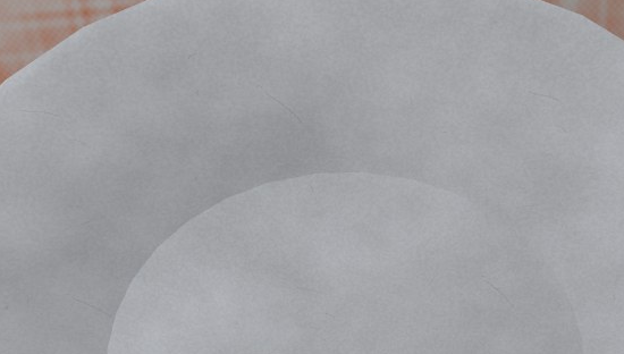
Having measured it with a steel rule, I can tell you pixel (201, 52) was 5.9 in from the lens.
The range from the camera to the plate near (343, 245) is 7.1 in.
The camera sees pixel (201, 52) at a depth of 5.9 in.
